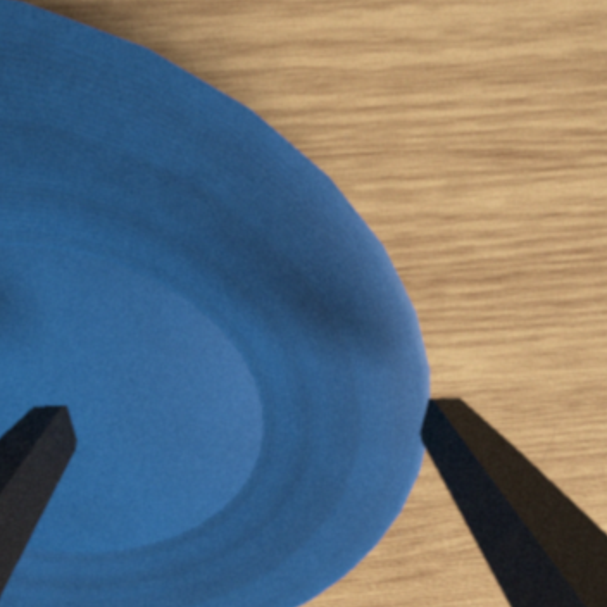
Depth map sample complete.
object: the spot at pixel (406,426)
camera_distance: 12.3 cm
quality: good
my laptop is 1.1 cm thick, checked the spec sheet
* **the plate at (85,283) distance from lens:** 9.7 cm
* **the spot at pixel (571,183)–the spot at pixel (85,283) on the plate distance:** 14.8 cm
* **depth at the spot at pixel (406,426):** 12.3 cm
